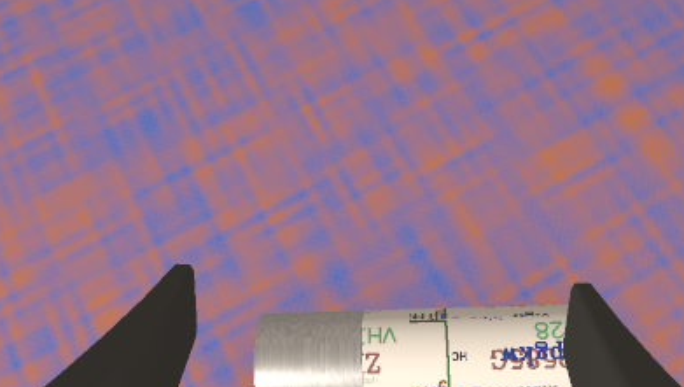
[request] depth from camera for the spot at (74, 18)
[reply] 0.224 m.
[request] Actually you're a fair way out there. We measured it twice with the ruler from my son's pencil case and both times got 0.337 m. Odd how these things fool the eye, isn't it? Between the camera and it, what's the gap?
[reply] 0.337 m.
